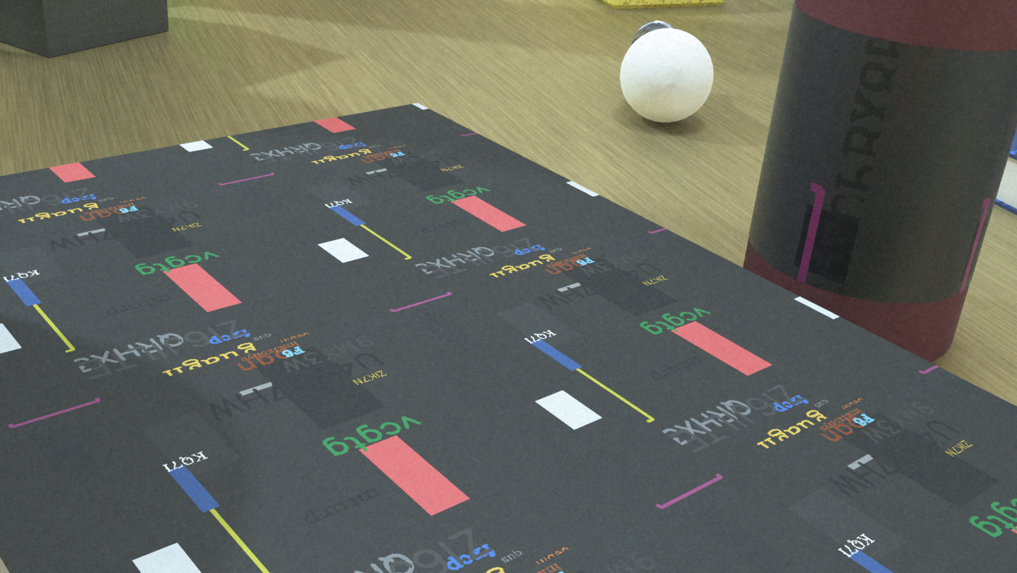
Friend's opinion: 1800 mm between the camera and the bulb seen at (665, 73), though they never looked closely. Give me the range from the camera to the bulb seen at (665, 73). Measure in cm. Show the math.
True span ≈ 2.7 cm
Endpoints: (625, 55), (707, 95)
Span in pixels = √((707 - 625)² + (95 - 55)²) = 91 px
Focal length ≈ 1130 px
Depth = focal length × true span / span in pixels = 1130 × 2.7 / 91 = 33.5 cm
